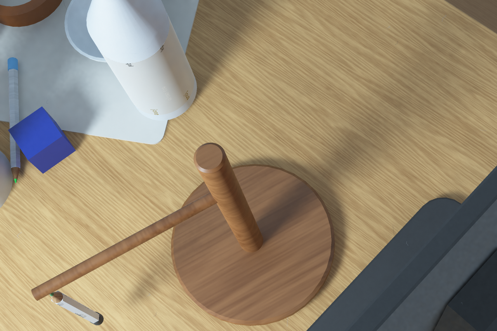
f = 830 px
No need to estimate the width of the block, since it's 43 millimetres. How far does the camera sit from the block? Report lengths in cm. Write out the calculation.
True size ≈ 4.3 cm (as stated)
Edge pixels: (23, 153), (59, 127)
Size in the image = √((59 − 23)² + (153 − 127)²) = 44 px
Depth = focal length × true size / size in the image = 830 × 4.3 / 44 = 81.1 cm
